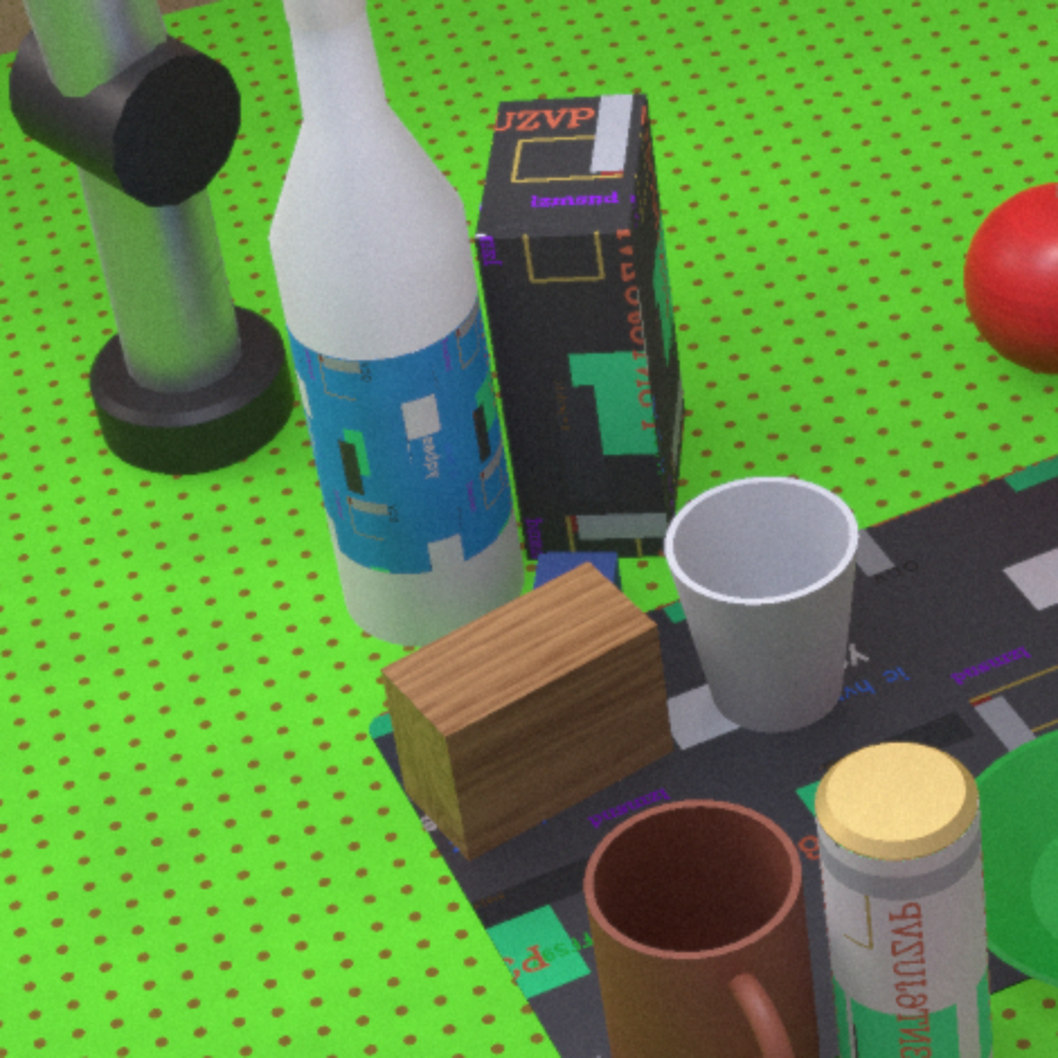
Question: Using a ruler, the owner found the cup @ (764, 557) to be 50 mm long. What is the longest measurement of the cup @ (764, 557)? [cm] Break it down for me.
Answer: Physical size ≈ 5.0 cm, as given
So the length is 5.0 cm.
